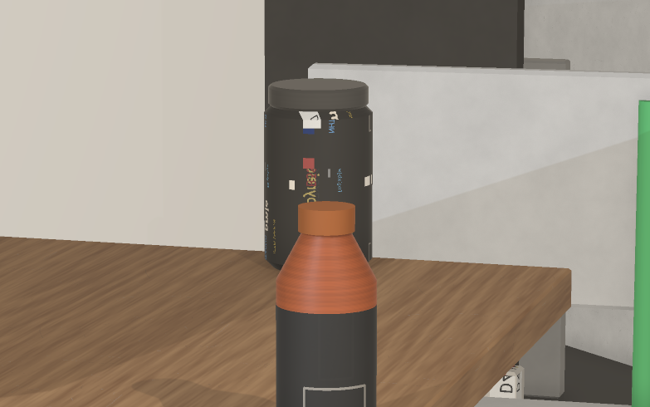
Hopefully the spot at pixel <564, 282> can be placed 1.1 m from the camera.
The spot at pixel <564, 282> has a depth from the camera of 1.9 m.
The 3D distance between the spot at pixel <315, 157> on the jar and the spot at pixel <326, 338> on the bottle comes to 0.5 m.
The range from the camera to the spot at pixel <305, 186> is 1.9 m.
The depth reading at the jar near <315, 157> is 1.9 m.
